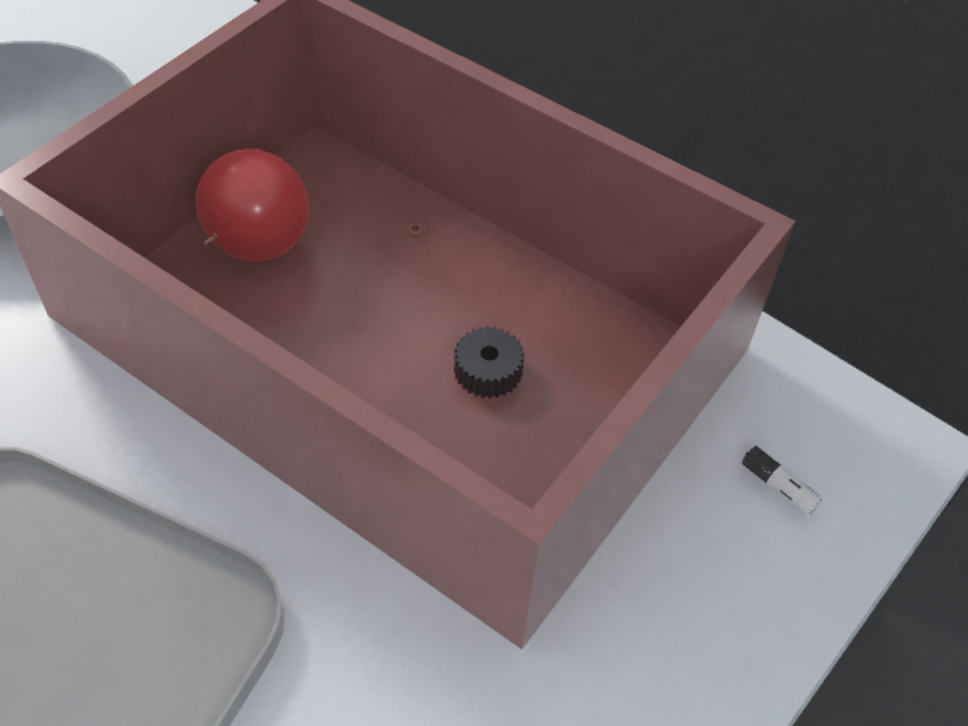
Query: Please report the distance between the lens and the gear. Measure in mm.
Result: The camera is 683mm from the gear.
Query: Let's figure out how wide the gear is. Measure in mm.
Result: Somewhere near 42mm.
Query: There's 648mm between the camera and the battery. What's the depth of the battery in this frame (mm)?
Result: You said it's 648mm.
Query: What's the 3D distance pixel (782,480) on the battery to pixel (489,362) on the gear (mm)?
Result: 190mm
